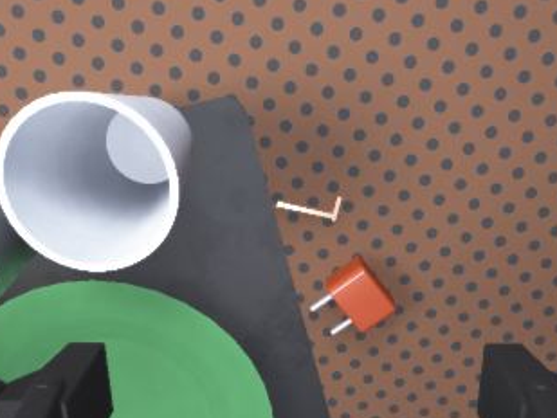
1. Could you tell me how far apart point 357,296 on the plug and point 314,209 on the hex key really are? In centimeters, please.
About 5 cm.
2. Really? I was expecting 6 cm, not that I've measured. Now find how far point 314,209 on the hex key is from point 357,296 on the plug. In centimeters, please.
About 5 cm.
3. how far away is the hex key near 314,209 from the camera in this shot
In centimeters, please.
About 31 cm.
